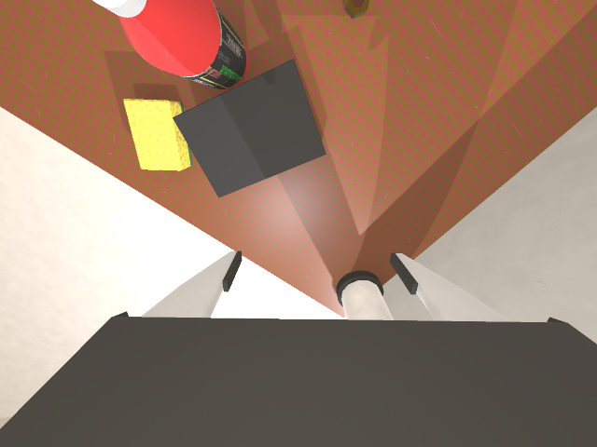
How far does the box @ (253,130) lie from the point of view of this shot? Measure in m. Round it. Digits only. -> 0.26
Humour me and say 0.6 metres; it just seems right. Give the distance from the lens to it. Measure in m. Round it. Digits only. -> 0.26
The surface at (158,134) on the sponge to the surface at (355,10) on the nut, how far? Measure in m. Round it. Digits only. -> 0.29
